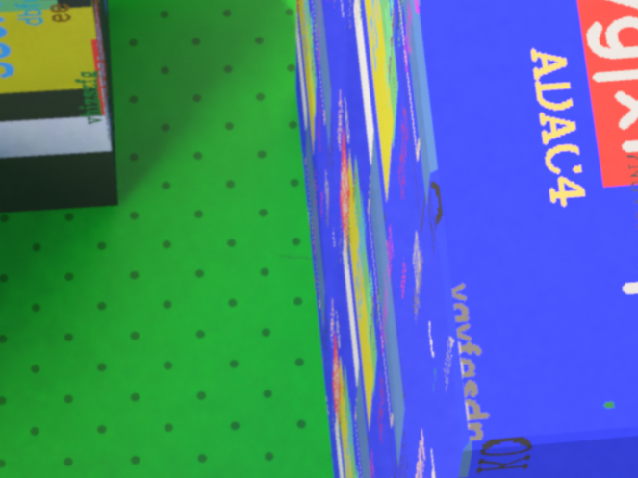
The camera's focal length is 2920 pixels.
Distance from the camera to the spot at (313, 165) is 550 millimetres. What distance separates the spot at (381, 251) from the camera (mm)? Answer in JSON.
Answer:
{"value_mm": 375}
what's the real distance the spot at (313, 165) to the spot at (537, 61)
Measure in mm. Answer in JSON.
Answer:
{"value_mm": 255}
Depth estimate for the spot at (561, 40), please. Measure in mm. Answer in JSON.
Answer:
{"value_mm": 297}
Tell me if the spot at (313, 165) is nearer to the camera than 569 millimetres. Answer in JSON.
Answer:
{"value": true}
